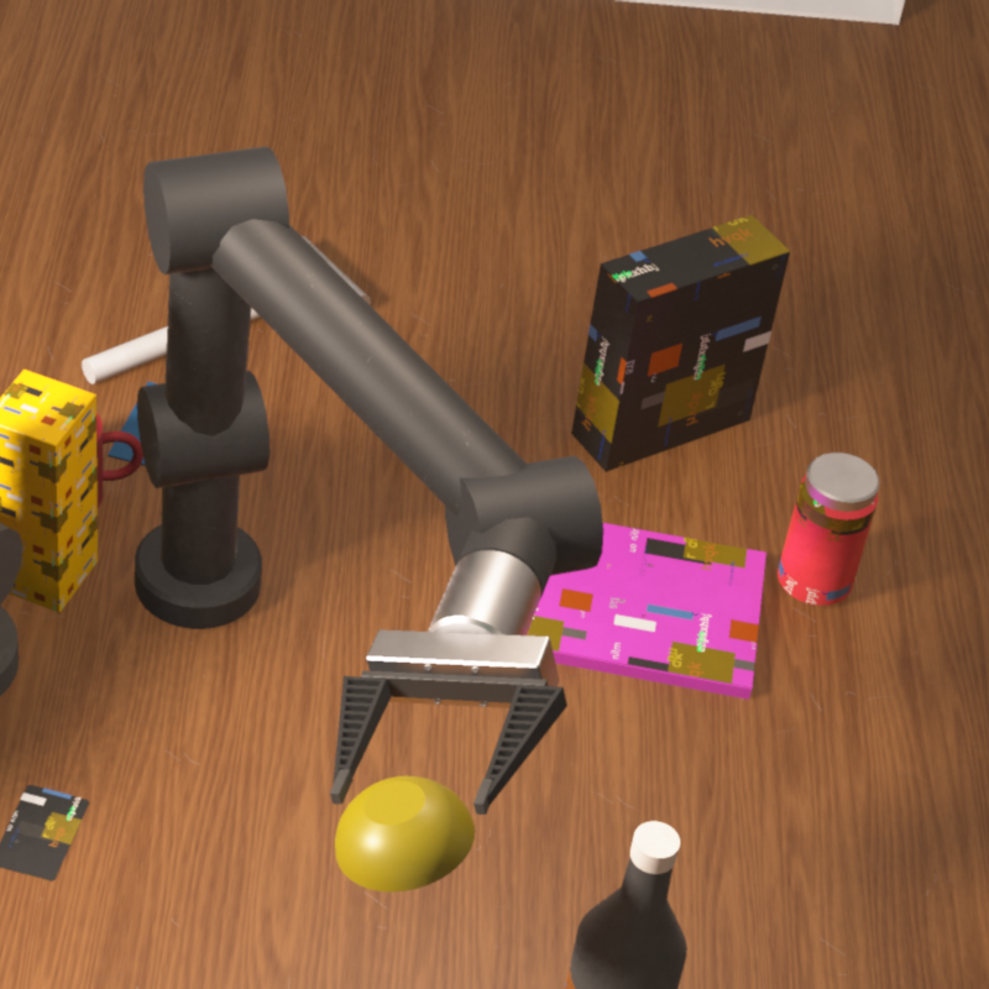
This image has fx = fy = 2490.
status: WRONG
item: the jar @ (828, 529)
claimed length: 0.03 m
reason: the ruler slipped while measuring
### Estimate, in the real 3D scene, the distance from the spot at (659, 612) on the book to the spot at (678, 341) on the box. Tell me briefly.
The distance is about 0.25 m.

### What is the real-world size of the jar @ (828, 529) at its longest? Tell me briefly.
0.14 m end to end.

